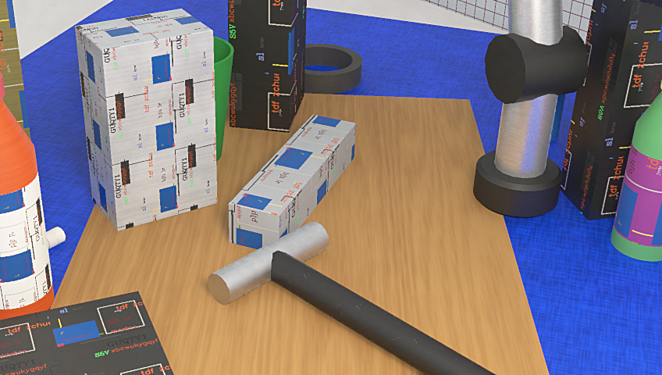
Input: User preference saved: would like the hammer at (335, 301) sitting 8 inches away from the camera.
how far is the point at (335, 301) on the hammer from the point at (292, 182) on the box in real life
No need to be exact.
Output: I get 6 inches.
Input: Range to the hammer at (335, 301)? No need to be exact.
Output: Estimated at 28 inches.
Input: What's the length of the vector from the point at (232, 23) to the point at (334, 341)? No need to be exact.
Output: Looks like 15 inches.
